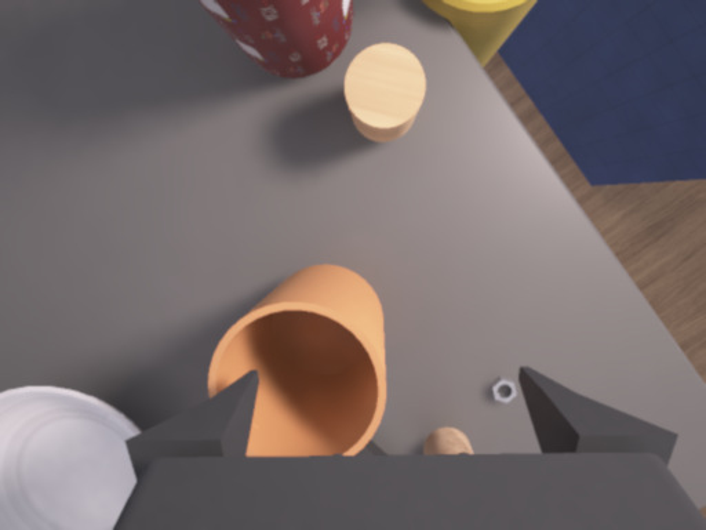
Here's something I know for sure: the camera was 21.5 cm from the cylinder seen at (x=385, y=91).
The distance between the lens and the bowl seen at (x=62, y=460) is 30.6 cm.
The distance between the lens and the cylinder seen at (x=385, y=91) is 21.5 cm.
